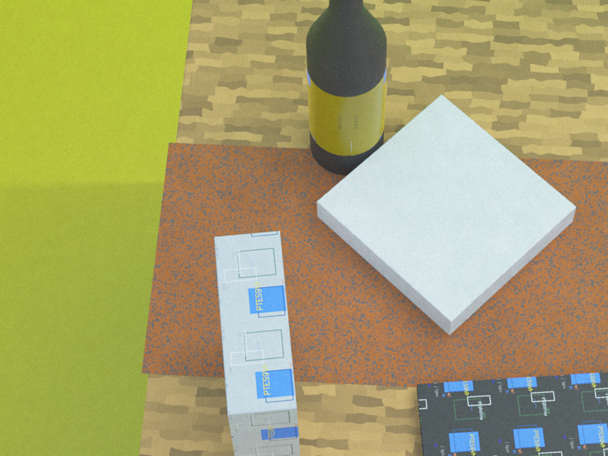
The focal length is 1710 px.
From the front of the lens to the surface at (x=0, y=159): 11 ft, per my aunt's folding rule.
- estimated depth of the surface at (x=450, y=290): 7 ft.
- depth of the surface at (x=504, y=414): 6.8 ft.
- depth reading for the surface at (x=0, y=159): 11 ft.
